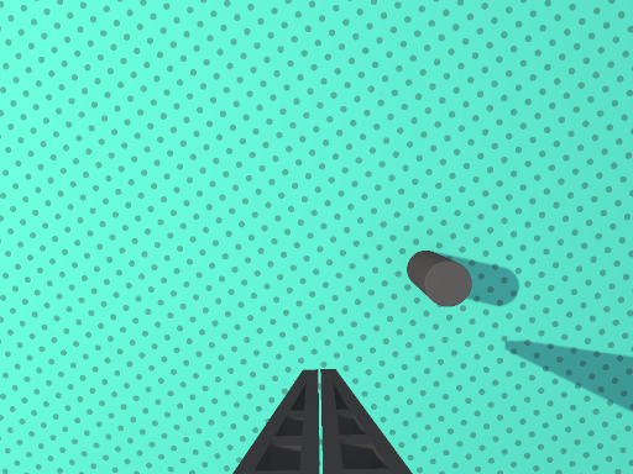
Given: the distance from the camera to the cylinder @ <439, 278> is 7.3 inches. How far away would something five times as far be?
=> 36.5 inches
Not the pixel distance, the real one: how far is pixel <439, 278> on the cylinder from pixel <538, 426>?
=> 4.6 inches
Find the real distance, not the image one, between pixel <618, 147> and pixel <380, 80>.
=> 5 inches
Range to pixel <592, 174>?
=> 8.8 inches
